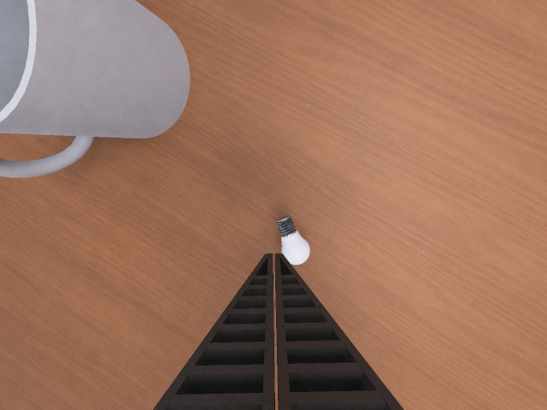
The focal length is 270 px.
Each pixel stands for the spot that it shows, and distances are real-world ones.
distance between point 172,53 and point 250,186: 9.8 centimeters
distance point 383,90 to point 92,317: 31.6 centimeters
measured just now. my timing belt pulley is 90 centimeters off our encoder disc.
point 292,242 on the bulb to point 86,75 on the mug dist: 13.9 centimeters
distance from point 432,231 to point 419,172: 4 centimeters
